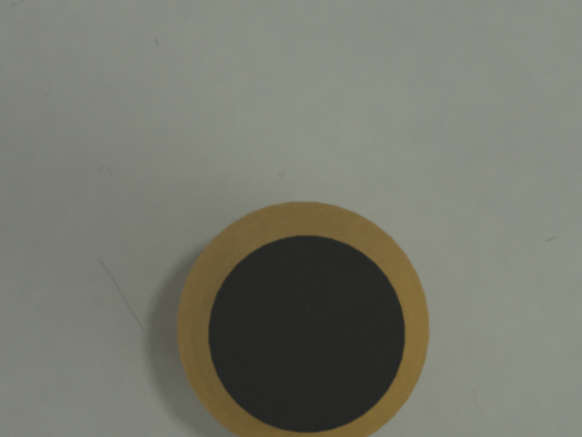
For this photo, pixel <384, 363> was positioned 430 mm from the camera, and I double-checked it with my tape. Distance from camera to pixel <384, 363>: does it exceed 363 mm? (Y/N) Y
